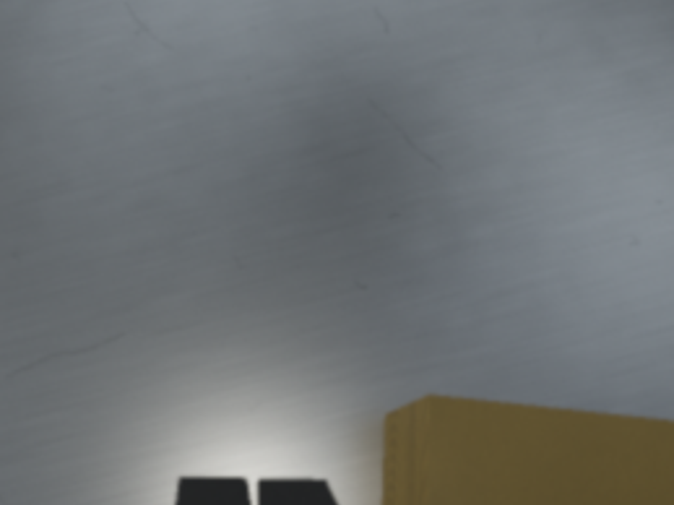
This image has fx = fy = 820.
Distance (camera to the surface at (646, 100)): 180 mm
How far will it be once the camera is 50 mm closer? 130 mm
